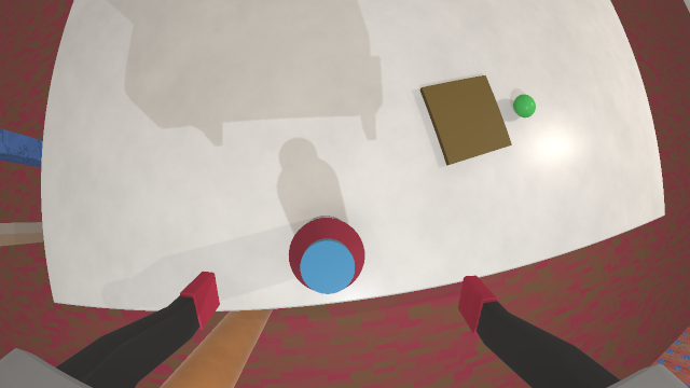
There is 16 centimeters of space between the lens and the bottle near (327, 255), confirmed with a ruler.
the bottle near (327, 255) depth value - 16 centimeters
